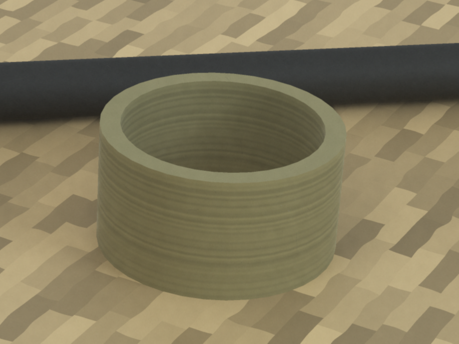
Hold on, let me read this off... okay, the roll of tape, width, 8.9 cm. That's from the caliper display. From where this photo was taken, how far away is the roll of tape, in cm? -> 65.5 cm.
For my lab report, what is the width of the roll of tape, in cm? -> 8.9 cm.
